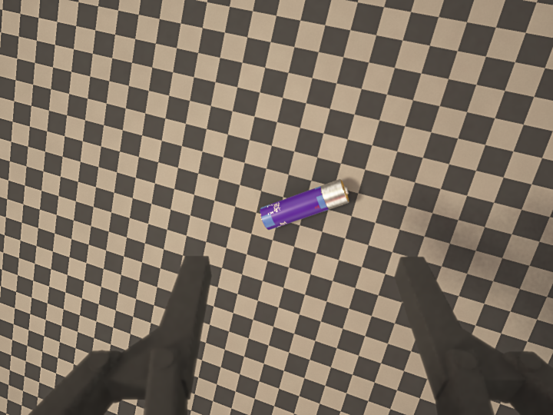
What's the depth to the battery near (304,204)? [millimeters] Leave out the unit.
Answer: 211
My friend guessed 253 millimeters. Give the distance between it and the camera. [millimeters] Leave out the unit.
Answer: 211
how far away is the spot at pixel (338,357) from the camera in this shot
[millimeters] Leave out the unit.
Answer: 238
